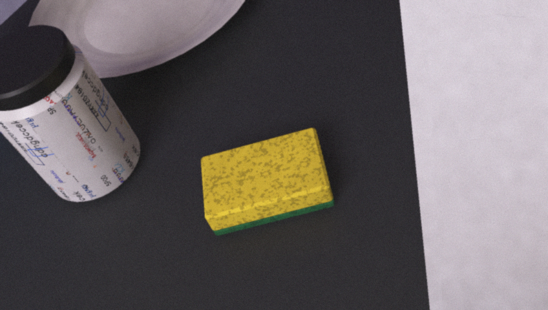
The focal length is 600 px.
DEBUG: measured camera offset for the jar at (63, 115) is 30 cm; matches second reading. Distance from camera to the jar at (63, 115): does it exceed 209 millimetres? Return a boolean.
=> true
